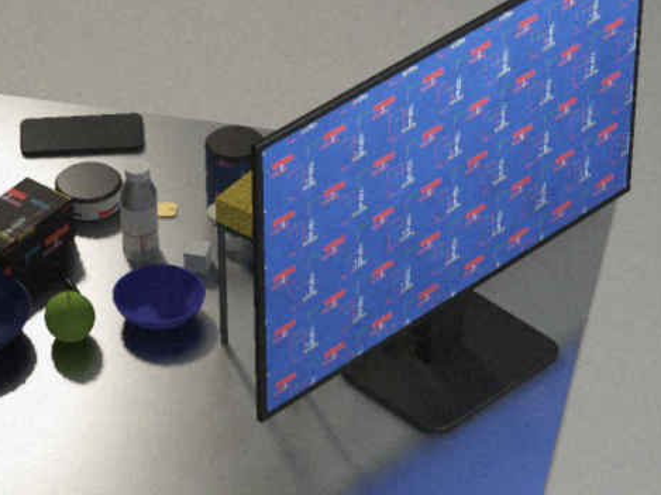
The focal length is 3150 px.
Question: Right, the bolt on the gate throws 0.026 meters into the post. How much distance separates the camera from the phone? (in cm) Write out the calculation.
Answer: Actual span: about 15.9 cm
Endpoints: (19, 137), (143, 131)
Span in pixels = sqrt((143 - 19)^2 + (137 - 131)^2) = 124 px
Distance = focal length * actual span / span in pixels = 3150 * 15.9 / 124 = 403.9 cm
